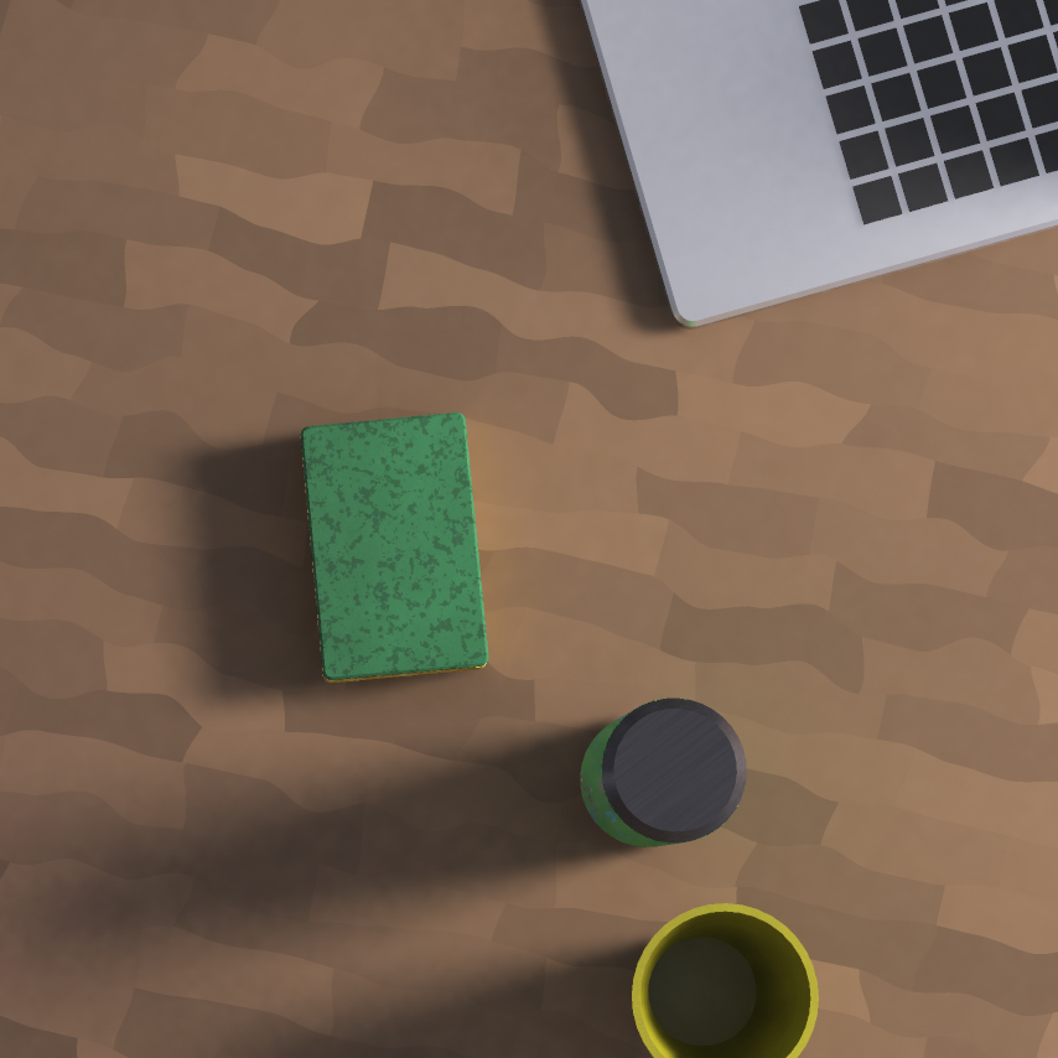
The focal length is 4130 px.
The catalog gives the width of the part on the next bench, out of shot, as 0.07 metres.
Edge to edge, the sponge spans 0.07 metres.
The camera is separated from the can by 1.51 metres.
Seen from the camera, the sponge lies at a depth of 1.62 metres.
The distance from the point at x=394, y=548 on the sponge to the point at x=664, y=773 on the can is 0.17 metres.
